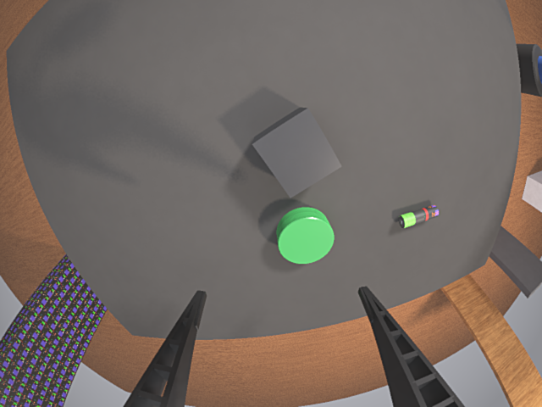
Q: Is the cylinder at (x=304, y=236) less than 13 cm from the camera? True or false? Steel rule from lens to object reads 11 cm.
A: True.
